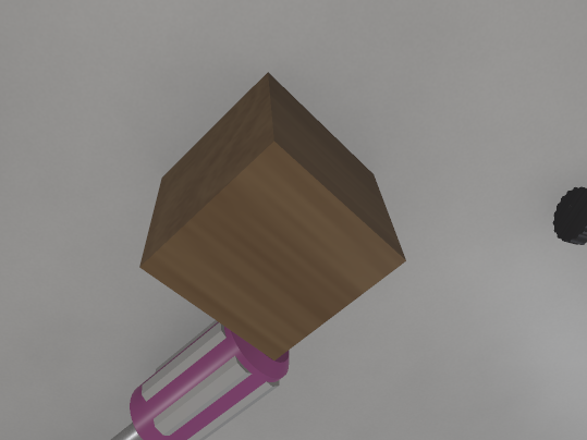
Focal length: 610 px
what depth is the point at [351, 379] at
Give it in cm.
Along the camera's viewing axis, the point at [351, 379] is 19.2 cm out.

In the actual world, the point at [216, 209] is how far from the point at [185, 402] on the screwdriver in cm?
The vector from the point at [185, 402] on the screwdriver to the point at [216, 209] has a length of 7 cm.

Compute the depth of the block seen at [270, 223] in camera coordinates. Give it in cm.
Measured from the camera, the block seen at [270, 223] is 11.5 cm away.

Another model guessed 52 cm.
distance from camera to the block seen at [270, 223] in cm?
The depth at the block seen at [270, 223] is 11.5 cm.

